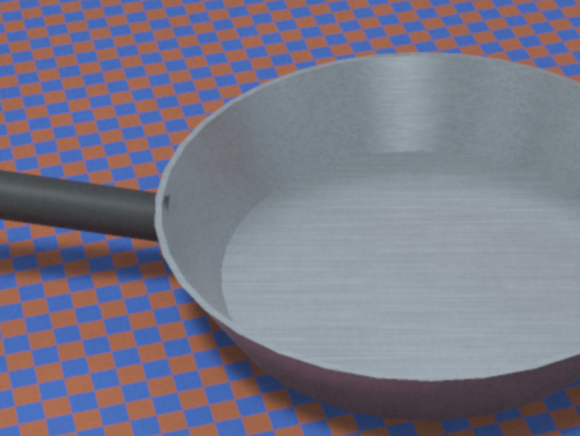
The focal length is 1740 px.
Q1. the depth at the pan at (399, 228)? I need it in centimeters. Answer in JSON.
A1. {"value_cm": 82.2}

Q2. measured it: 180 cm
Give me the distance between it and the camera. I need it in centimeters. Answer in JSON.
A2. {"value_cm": 180}

